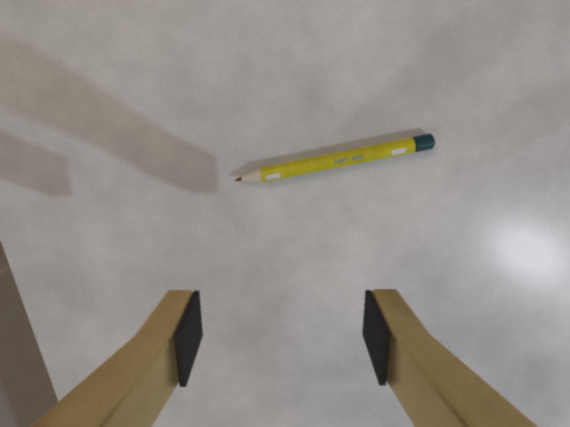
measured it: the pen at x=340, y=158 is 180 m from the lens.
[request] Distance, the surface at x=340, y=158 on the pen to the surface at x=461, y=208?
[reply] I'd say 71 mm.
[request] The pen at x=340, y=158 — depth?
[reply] That 180 m doesn't fit this picture. I'd estimate 176 mm.
